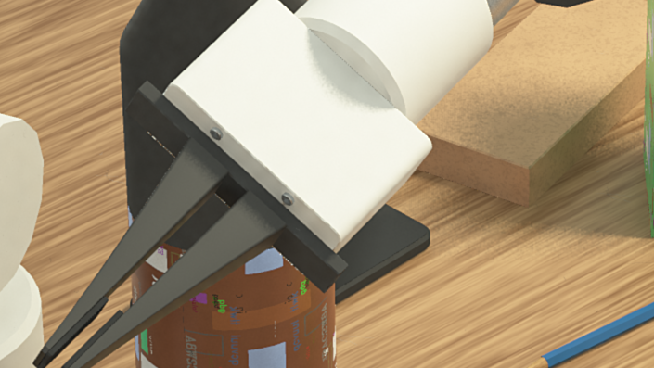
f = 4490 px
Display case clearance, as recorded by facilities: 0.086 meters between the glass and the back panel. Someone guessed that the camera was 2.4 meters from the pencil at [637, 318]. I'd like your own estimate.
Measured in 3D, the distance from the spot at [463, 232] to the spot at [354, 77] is 0.6 meters.
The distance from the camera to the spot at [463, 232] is 2.2 meters.
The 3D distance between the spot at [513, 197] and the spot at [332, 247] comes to 0.6 meters.
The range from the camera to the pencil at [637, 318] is 2.1 meters.
